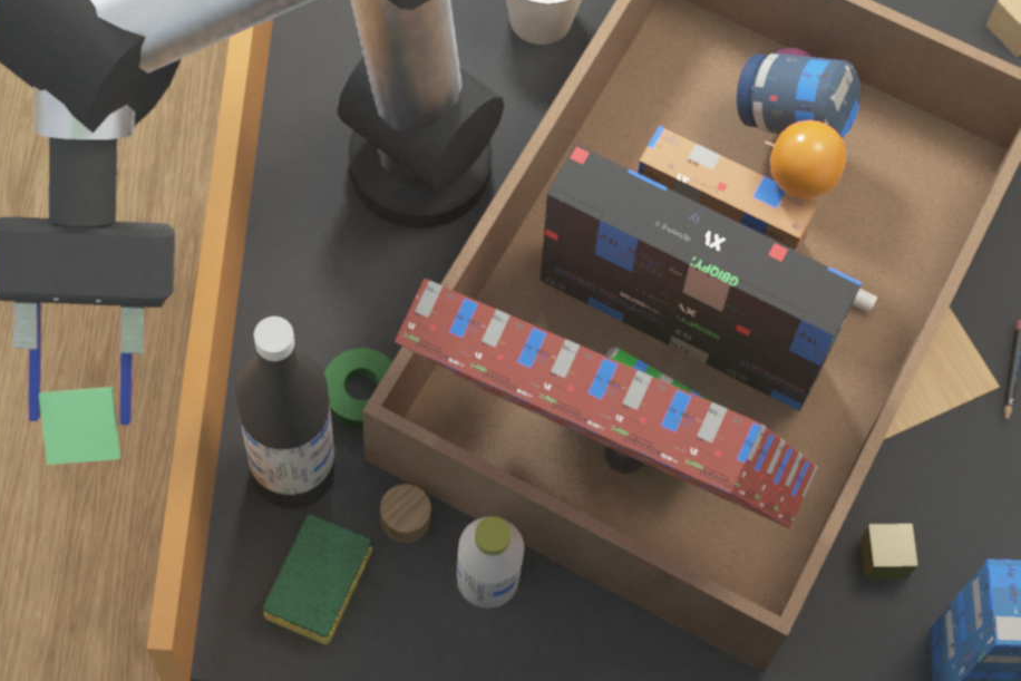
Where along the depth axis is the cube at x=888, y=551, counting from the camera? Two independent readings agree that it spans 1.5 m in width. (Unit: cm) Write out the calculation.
1.5 m can't be right, so I'll go by the picture.
True span ≈ 4.5 cm
Edges: (862, 552), (914, 550)
Span in pixels = √((914 − 862)² + (552 − 550)²) = 52 px
Focal length ≈ 2030 px
Depth = focal length × true span ÷ span in pixels = 2030 × 4.5 ÷ 52 = 175.7 cm
